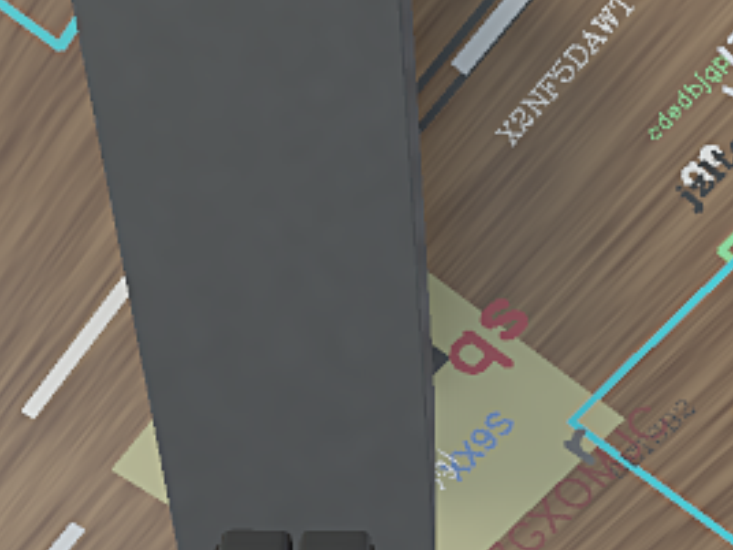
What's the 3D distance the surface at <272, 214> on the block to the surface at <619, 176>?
10cm

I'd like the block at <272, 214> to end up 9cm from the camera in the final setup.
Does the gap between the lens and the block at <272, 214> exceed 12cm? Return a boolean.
true

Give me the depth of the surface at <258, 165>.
19cm

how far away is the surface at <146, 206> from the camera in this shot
19cm

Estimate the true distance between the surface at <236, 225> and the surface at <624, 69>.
11cm

